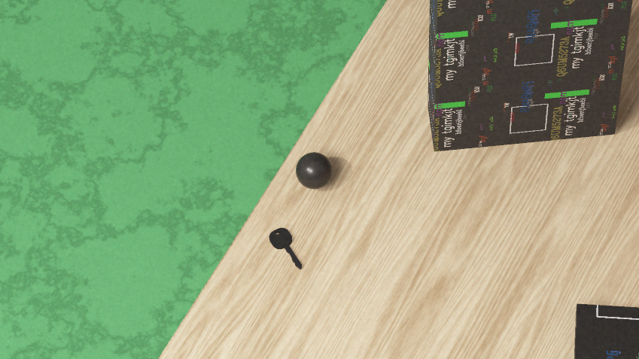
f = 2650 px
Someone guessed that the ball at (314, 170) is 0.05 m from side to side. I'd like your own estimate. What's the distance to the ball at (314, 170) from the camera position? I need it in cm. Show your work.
Real size ≈ 3.9 cm
Opposite edges: (296, 170), (332, 170)
Size in the image = 332 - 296 = 36 px
Depth = focal length × real size / size in the image = 2650 × 3.9 / 36 = 287.1 cm
